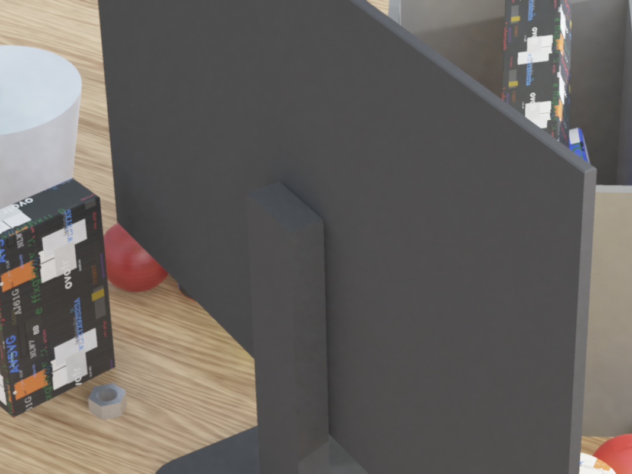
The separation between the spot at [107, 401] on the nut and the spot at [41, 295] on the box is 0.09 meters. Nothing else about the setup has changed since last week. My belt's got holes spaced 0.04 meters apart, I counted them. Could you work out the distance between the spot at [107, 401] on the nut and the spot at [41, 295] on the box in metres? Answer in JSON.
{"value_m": 0.09}
